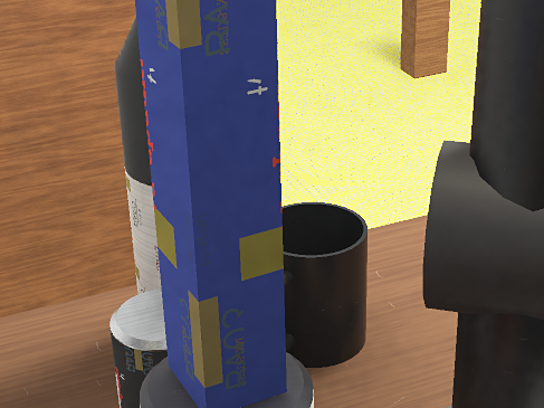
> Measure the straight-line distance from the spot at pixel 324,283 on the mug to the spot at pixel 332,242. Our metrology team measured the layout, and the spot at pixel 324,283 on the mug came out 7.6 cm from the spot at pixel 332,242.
7.6 cm.
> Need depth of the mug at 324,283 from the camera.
78.5 cm.
